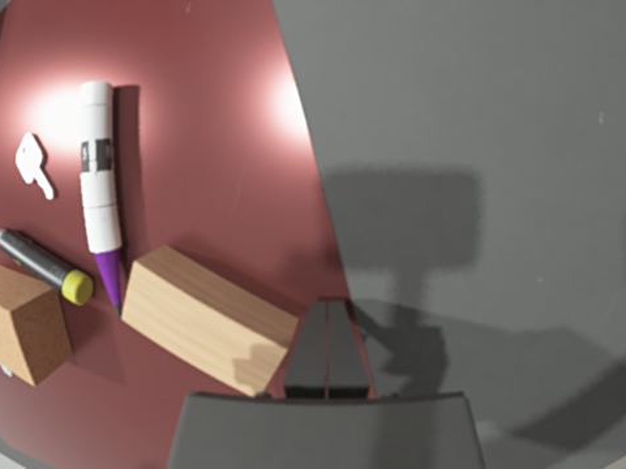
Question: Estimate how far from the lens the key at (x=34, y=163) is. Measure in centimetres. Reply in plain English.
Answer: I'd estimate 13.9 centimeters.

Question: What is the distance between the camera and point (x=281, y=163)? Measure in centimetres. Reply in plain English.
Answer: Approximately 12.8 centimeters.

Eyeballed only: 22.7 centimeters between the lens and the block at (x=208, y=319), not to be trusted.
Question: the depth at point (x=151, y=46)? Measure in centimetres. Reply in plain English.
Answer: 12.1 centimeters, roughly.

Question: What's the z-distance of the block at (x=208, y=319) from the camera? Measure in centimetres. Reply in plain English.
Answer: Roughly 11.9 centimeters.

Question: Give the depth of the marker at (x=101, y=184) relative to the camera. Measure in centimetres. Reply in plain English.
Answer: The camera is 12.6 centimeters from the marker at (x=101, y=184).

